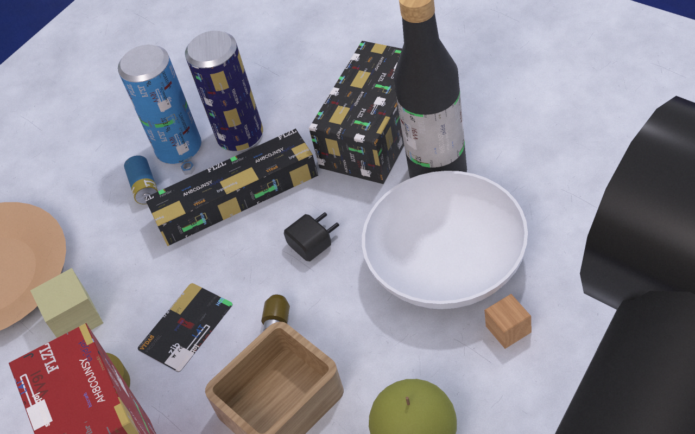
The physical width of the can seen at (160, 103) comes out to 5.1 cm.
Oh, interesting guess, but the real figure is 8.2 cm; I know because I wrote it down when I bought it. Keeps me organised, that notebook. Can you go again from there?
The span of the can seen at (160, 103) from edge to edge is 8.2 cm.
